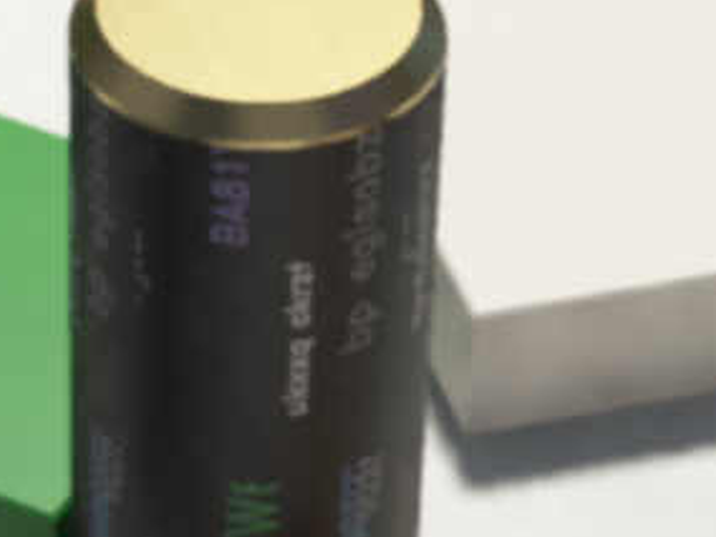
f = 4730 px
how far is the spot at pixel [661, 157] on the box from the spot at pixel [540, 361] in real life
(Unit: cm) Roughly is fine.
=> Close to 5 cm.
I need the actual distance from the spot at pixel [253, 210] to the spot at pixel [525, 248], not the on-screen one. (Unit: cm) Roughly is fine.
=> approx 15 cm
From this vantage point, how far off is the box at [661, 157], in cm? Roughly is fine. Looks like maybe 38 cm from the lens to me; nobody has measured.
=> Its depth is about 81 cm.
